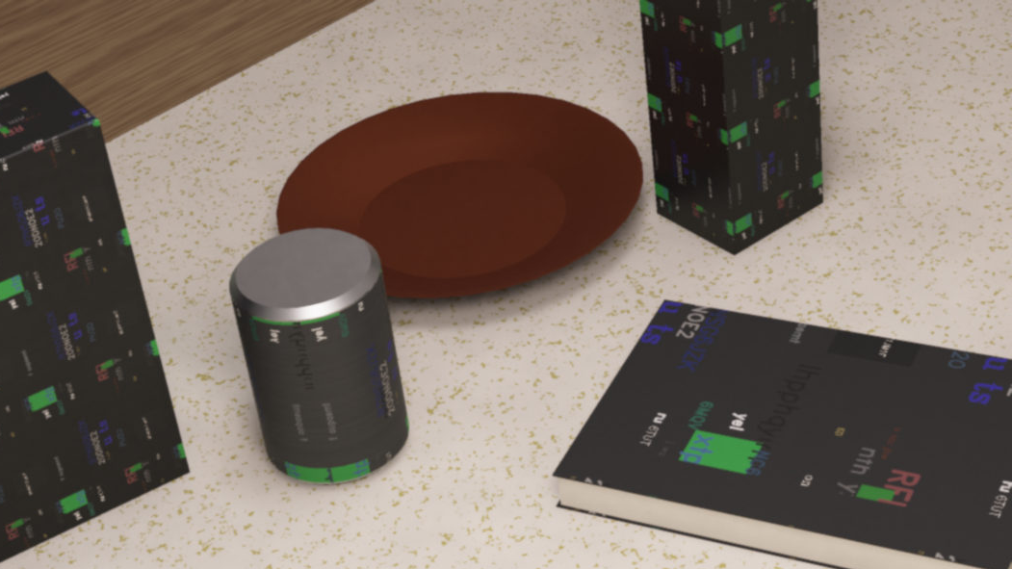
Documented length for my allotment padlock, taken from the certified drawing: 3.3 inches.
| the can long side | 5 inches |
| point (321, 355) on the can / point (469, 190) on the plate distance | 10.7 inches |
